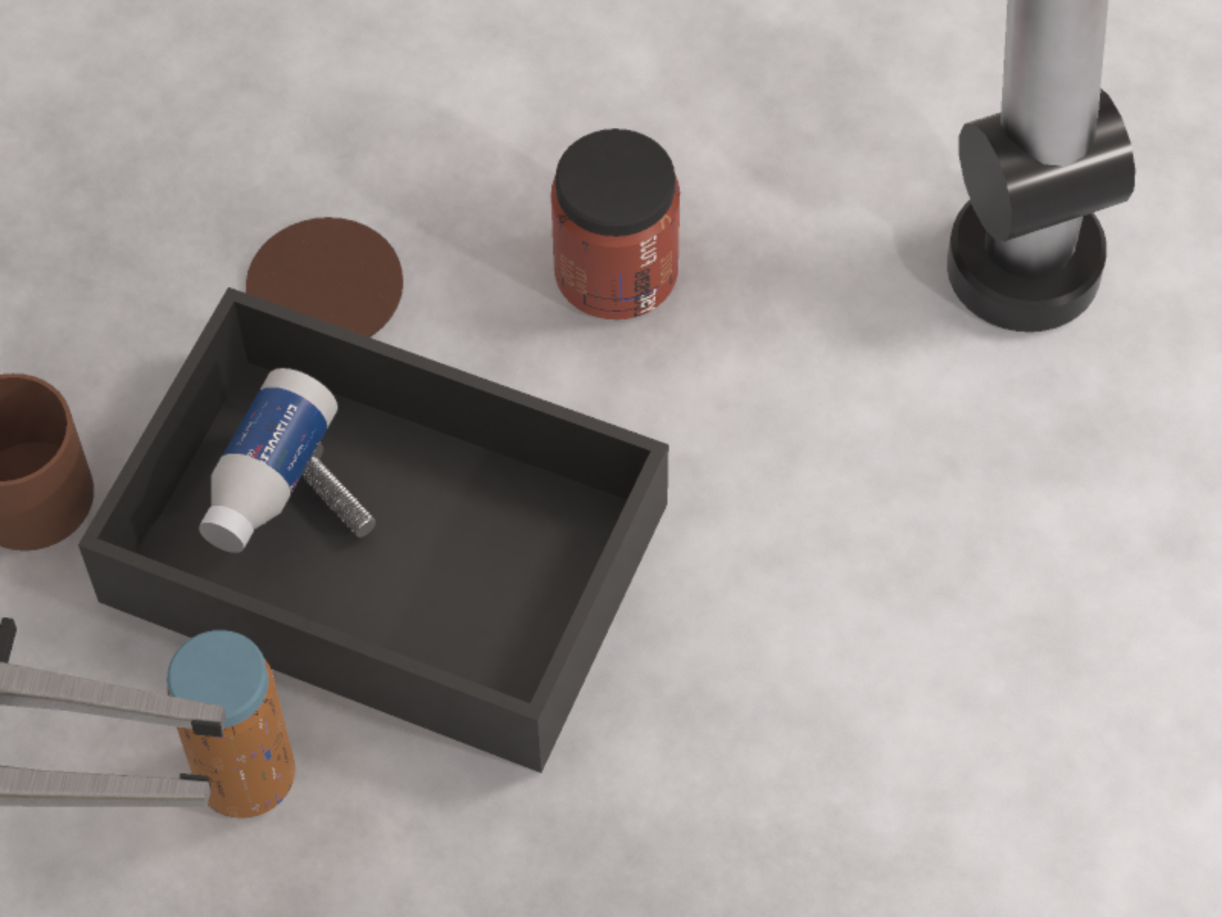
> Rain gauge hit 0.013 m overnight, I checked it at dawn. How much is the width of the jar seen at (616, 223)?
~0.08 m.
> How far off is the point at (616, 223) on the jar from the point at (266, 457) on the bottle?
~0.26 m.
